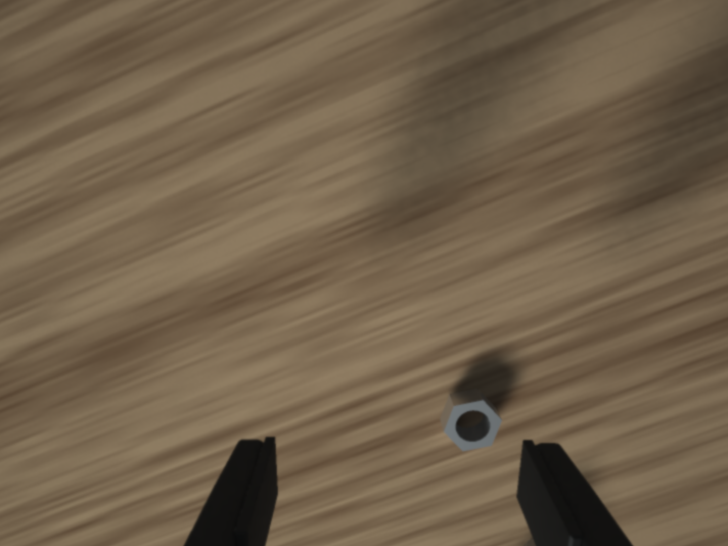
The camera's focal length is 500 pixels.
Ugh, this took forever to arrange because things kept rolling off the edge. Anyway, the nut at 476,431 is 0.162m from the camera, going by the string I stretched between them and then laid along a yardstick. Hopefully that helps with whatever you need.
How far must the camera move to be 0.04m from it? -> 0.122m
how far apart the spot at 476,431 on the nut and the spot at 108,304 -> 0.124m
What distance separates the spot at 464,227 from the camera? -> 0.151m
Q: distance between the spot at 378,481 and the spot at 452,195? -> 0.099m
